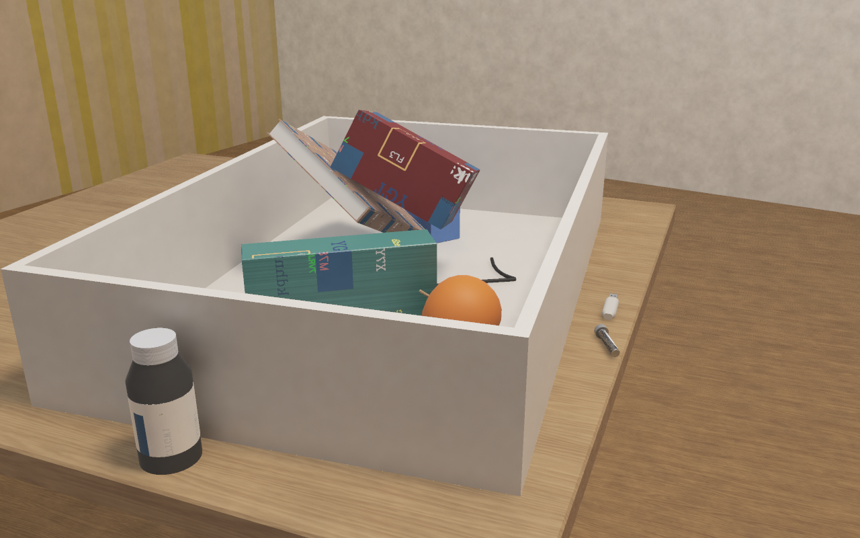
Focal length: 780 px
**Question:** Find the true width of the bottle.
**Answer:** 44 millimeters

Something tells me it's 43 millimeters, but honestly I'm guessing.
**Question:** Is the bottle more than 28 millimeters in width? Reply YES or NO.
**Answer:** YES

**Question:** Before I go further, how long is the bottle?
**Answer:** 103 millimeters

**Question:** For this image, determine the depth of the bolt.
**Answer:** 720 millimeters

